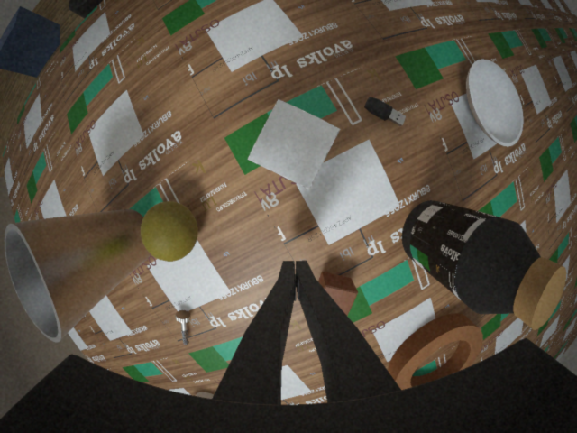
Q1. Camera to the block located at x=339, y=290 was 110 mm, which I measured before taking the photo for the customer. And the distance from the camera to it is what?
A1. 110 mm

